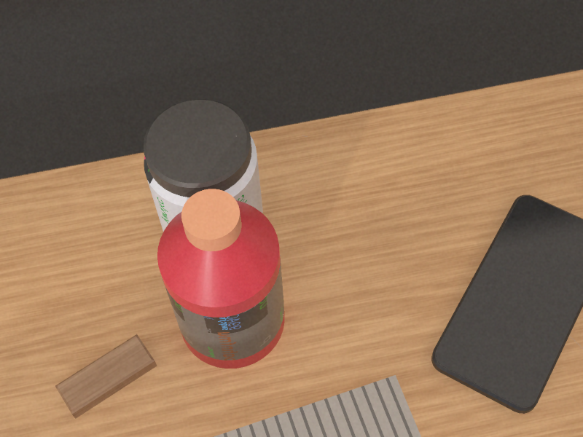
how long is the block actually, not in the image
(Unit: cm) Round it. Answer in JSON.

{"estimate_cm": 6}

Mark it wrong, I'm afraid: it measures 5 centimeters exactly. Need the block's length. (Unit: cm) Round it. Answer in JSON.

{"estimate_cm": 5}

